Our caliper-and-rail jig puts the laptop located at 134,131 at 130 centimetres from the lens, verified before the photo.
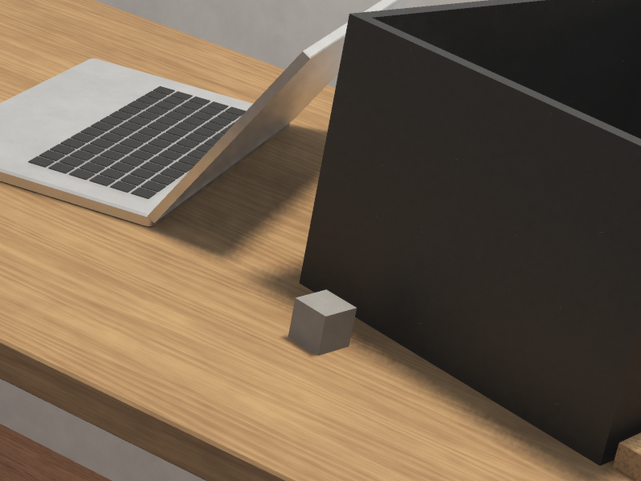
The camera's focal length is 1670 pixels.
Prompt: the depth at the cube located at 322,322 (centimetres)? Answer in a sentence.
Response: The depth is 102.3 centimeters.

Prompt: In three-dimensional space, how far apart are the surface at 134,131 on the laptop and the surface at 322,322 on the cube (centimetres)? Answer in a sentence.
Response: I get 34 centimeters.

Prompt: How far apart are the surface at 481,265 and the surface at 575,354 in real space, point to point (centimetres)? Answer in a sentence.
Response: It comes to 8.3 centimeters.

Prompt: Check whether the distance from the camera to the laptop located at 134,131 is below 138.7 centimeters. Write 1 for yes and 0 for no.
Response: 1

